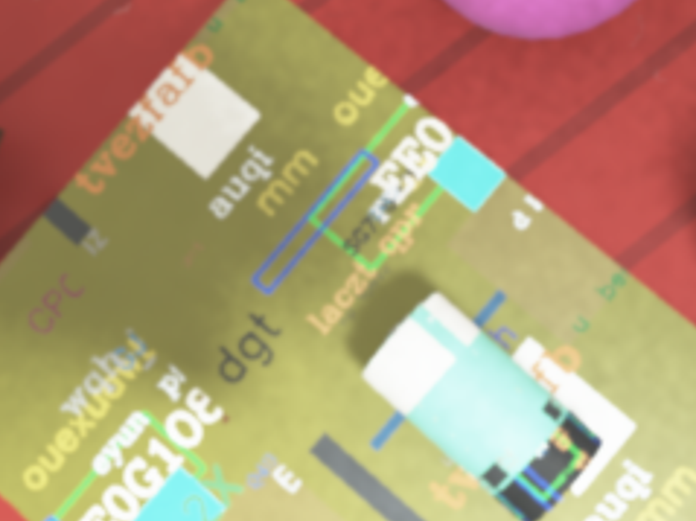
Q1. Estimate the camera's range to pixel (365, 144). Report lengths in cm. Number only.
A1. 26.1

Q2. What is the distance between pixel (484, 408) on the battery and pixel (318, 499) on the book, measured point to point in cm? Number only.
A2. 5.2

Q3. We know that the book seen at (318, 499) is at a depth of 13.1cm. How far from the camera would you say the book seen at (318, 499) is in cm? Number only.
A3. 13.1

